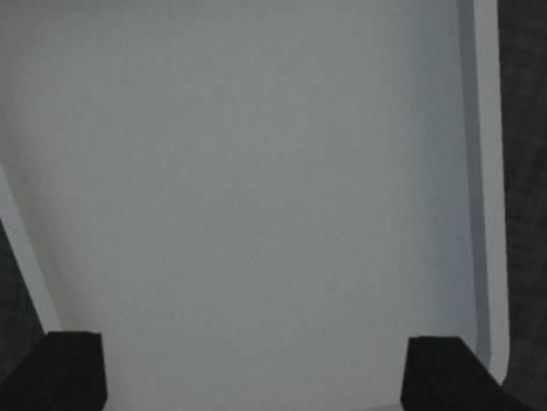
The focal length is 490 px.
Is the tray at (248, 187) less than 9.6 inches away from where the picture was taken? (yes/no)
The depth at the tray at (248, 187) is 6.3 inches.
yes
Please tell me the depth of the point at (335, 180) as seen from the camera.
6.3 inches
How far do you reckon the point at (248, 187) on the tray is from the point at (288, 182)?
0.5 inches
